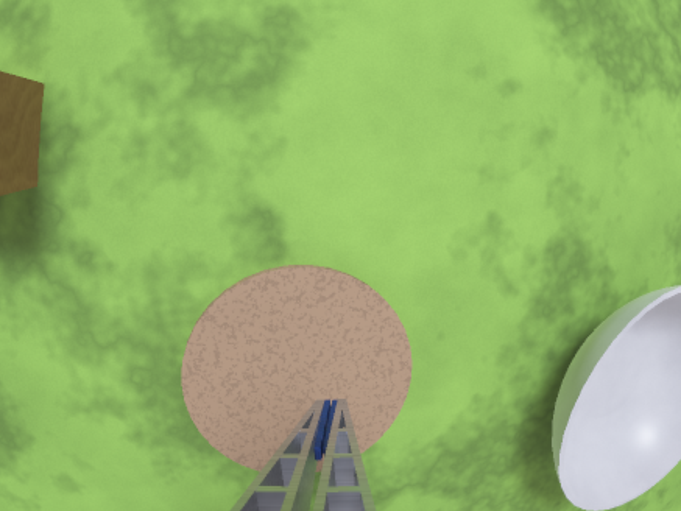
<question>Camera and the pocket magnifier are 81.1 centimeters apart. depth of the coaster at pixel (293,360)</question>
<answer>Roughly 18.4 centimeters.</answer>
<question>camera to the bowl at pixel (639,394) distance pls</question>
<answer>Roughly 23.9 centimeters.</answer>
